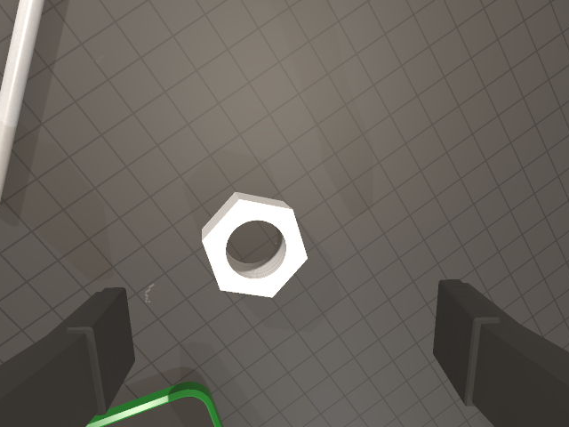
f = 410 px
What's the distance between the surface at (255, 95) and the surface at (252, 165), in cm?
2.5 cm
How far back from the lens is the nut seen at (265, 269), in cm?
14.8 cm
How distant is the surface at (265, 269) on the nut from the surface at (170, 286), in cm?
3.7 cm
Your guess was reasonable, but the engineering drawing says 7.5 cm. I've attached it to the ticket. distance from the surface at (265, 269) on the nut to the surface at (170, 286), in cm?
7.5 cm
